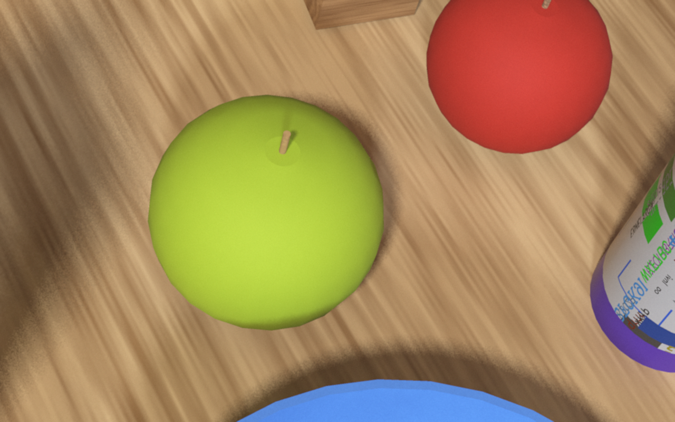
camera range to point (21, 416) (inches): 18
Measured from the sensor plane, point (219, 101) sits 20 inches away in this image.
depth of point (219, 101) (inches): 20
